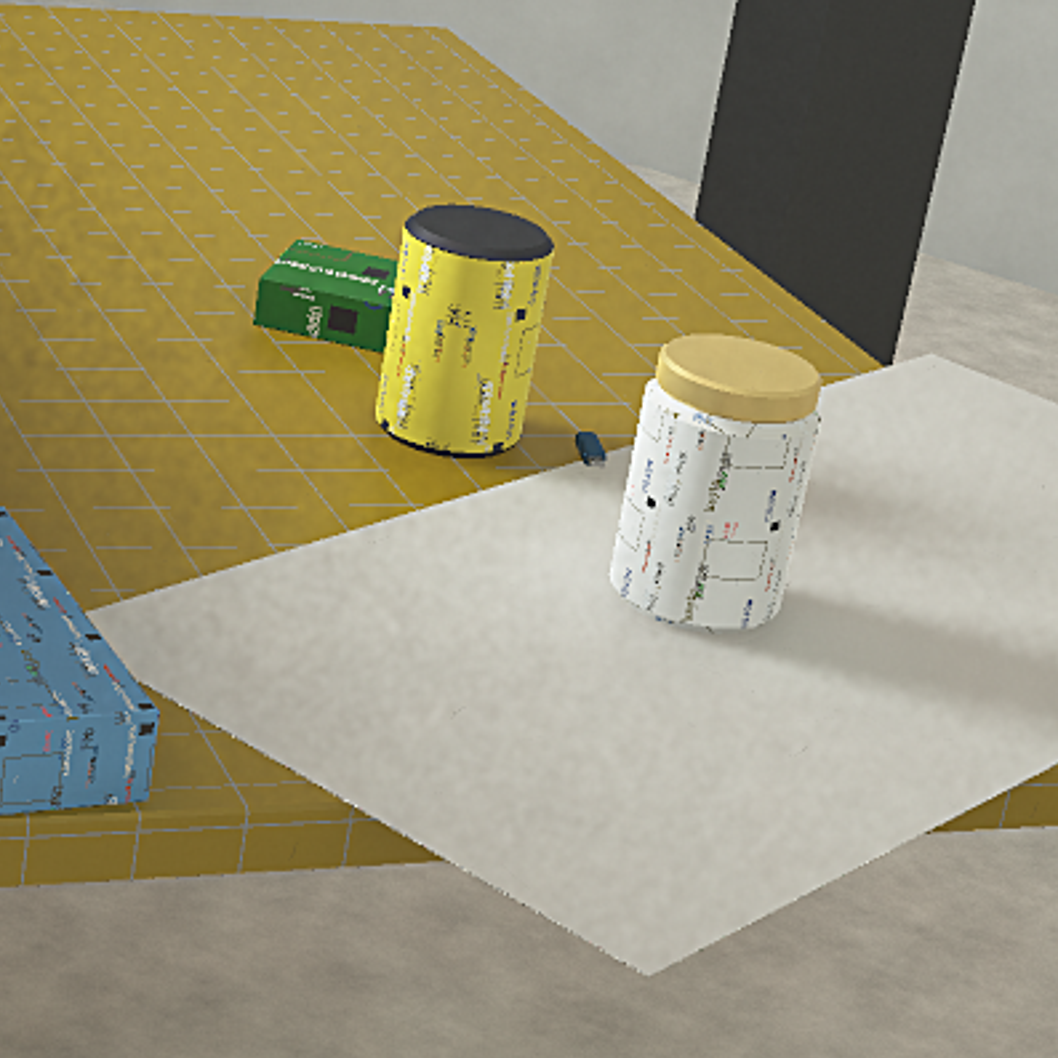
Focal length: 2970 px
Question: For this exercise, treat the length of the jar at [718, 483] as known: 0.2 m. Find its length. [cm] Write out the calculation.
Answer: Actual span = 20.0 cm (your figure)
So the length is 20.0 cm.
